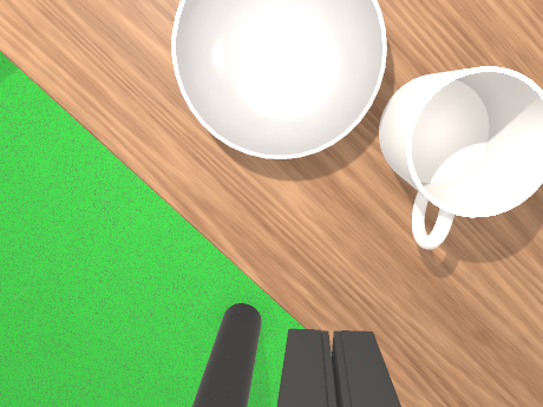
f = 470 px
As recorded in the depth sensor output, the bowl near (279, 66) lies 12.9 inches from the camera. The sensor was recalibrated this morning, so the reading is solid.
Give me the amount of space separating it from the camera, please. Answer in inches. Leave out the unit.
12.9
